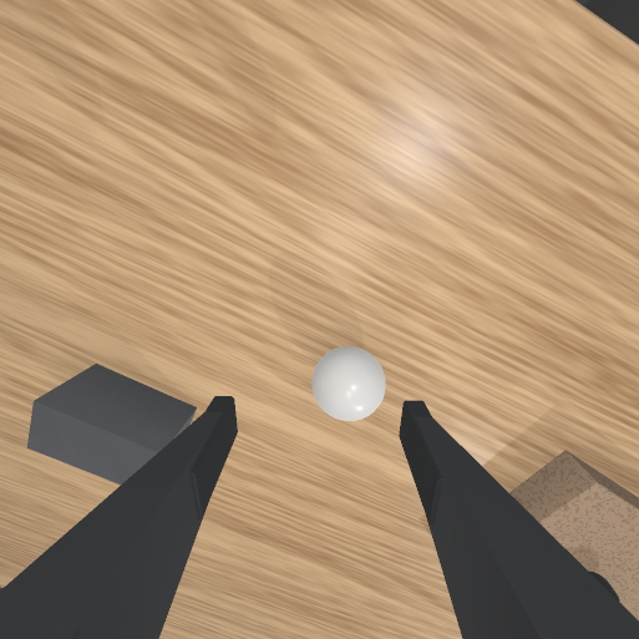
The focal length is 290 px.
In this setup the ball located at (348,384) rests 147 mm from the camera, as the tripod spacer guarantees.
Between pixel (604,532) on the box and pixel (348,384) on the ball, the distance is 206 mm.
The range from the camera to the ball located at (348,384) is 147 mm.
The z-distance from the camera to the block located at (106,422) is 167 mm.
